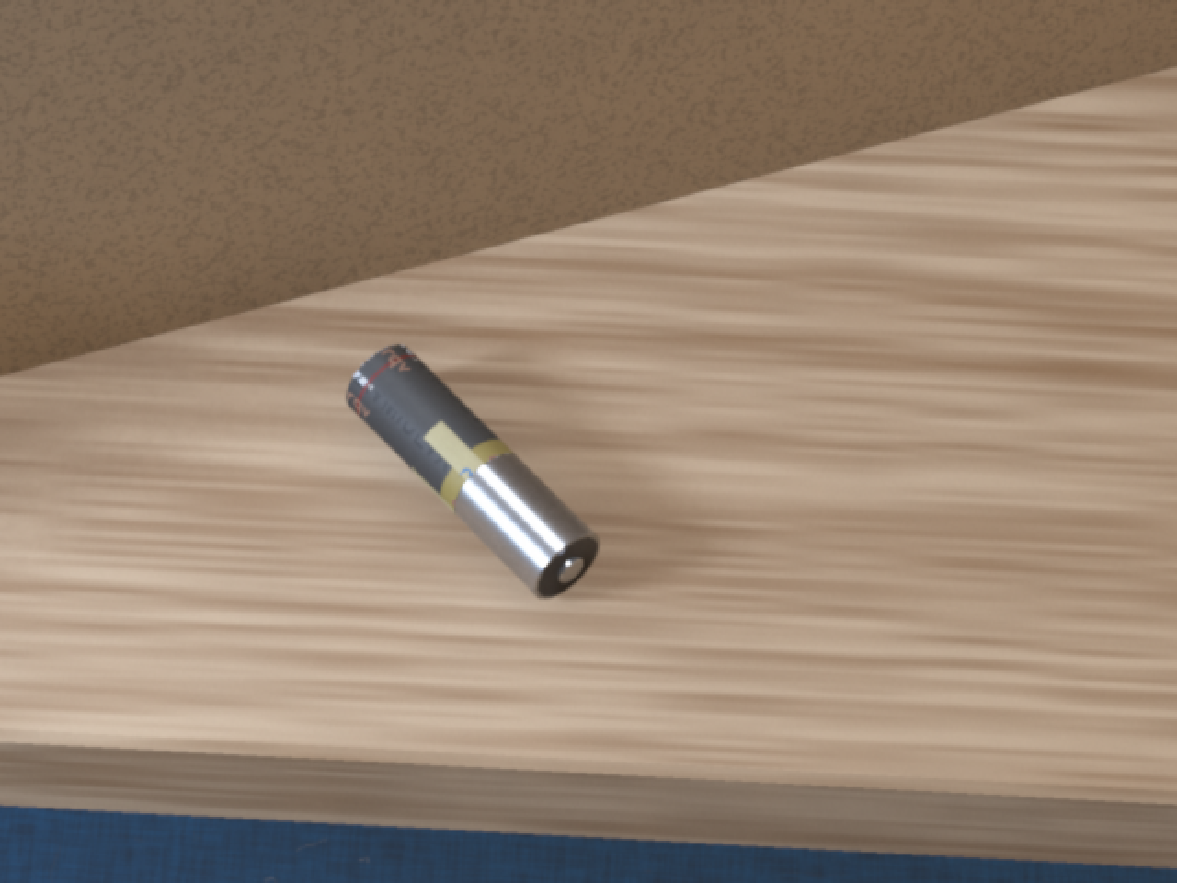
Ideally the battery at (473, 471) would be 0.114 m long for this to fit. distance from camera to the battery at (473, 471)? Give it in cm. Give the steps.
Real size ≈ 6.8 cm
Opposite edges: (364, 363), (579, 578)
Size in the image = √((579 - 364)² + (578 - 363)²) = 304 px
Focal length ≈ 4020 px
Distance from the camera = focal length × real size / size in the image = 4020 × 6.8 / 304 = 89.9 cm
